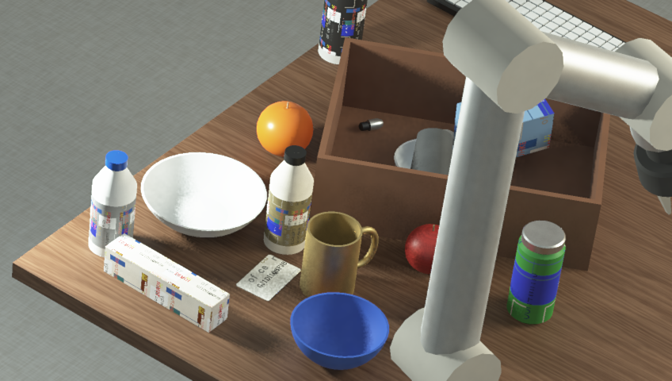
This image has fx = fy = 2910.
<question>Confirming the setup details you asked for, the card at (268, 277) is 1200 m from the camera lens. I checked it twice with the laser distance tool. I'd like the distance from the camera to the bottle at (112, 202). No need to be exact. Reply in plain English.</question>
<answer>Its depth is about 4 m.</answer>
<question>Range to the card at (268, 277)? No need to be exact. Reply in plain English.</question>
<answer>That 1200 m doesn't fit this picture. I'd estimate 4 m.</answer>
